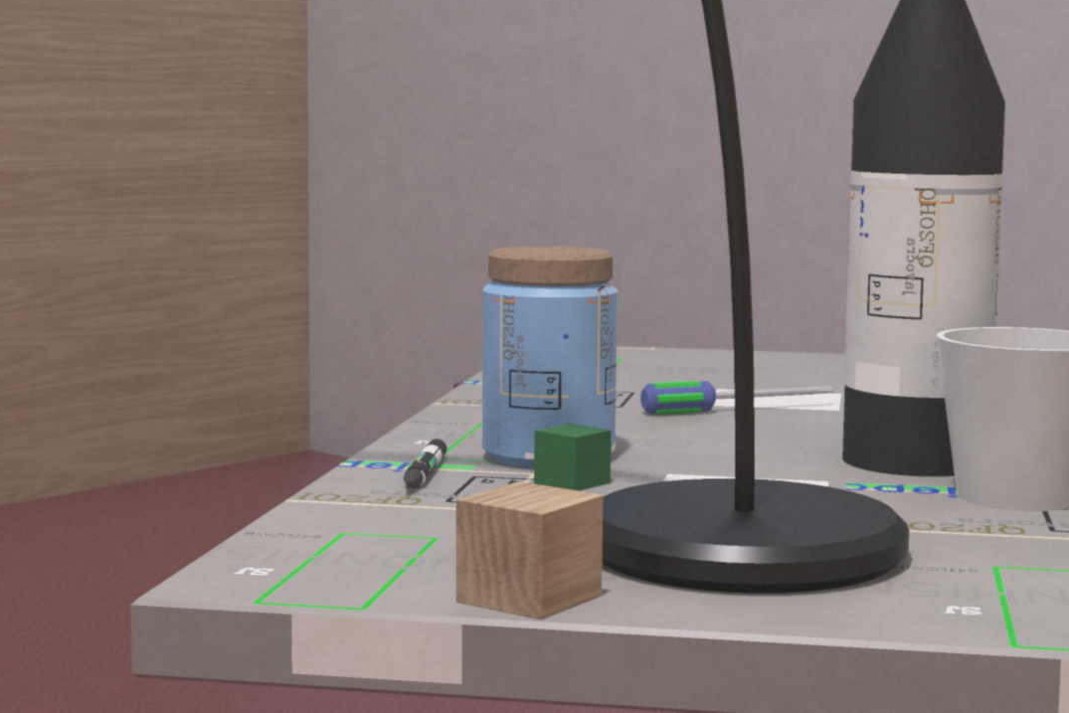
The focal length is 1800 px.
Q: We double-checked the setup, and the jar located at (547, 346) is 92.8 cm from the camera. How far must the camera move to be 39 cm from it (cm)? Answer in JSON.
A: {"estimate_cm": 53.8}
